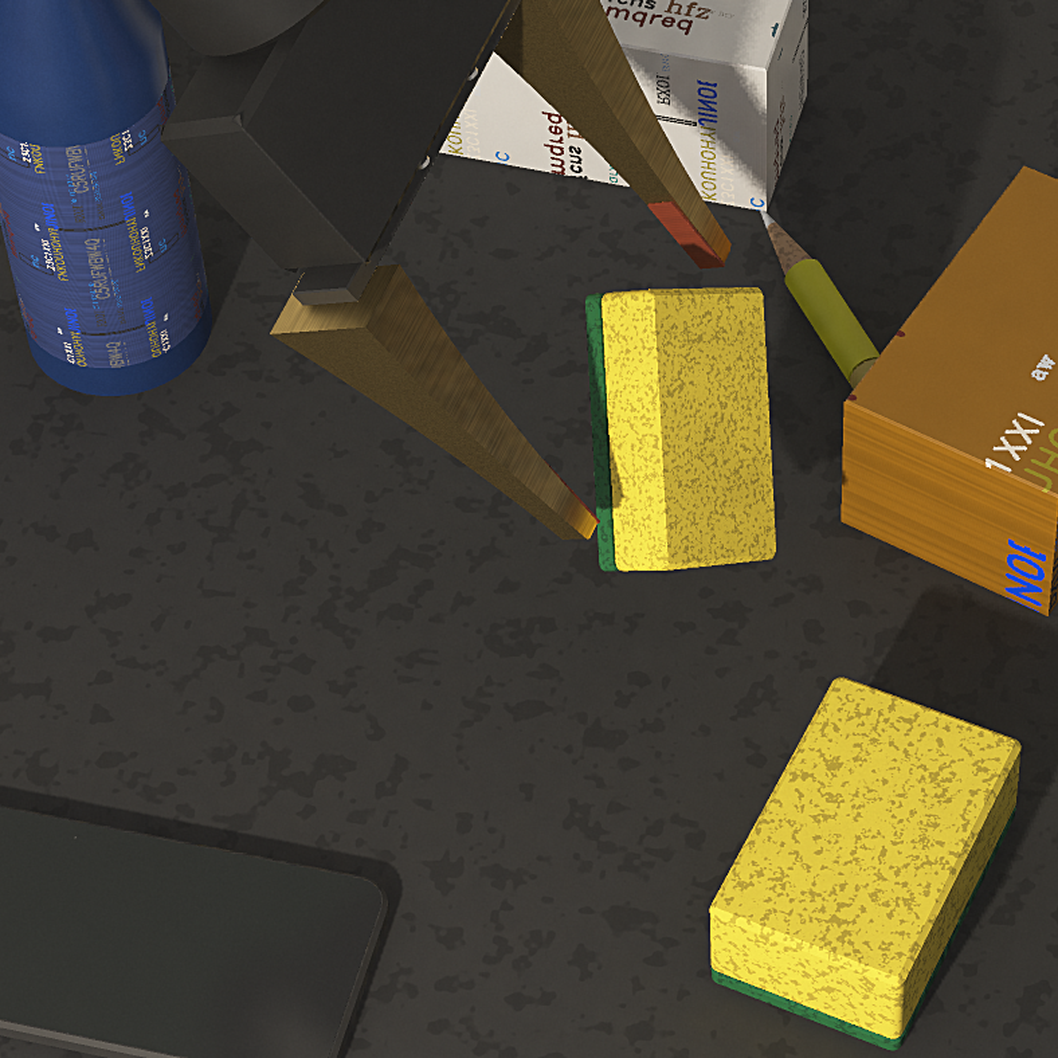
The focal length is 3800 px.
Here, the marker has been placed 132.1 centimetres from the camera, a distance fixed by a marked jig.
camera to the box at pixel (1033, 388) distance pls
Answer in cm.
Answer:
About 123.1 centimetres.
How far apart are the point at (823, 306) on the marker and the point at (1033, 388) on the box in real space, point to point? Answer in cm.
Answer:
About 11.6 centimetres.
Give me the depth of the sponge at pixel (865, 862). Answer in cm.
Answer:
About 114.5 centimetres.
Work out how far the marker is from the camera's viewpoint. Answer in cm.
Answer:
132.1 centimetres.
